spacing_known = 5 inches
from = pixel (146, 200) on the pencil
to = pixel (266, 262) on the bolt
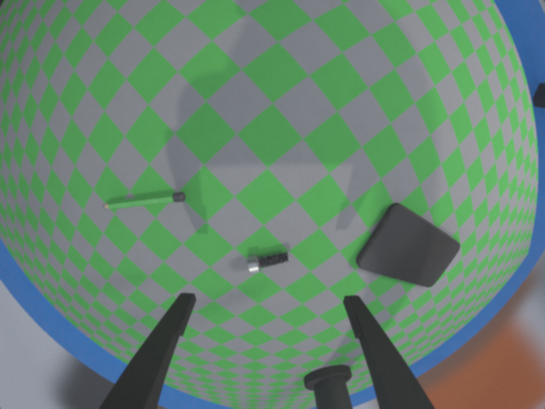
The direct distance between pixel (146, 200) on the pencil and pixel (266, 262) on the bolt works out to 5 inches.
